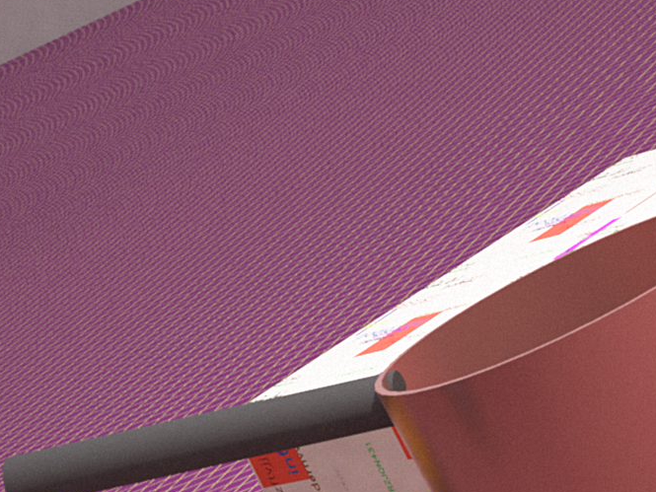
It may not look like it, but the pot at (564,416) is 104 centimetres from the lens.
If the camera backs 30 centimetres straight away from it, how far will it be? 134 centimetres
